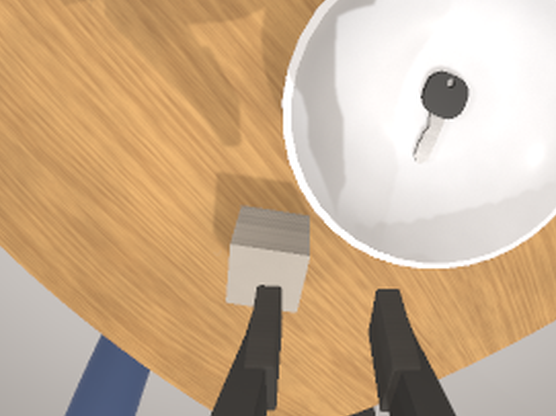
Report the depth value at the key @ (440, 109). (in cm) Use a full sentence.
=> Relative to the camera, the key @ (440, 109) sits at a depth of 15.4 centimeters.
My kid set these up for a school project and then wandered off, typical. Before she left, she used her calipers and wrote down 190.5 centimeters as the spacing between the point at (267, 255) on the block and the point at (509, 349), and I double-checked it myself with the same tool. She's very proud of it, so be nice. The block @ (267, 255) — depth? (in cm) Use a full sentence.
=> The block @ (267, 255) is at a depth of 16.5 centimeters.
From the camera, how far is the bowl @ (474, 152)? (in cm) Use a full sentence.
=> Relative to the camera, the bowl @ (474, 152) sits at a depth of 16.7 centimeters.
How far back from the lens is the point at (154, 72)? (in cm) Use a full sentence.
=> Seen from the camera, the point at (154, 72) lies at a depth of 16.3 centimeters.
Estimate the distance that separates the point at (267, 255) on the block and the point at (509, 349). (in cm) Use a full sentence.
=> From the point at (267, 255) on the block to the point at (509, 349) it is 190.5 centimeters.
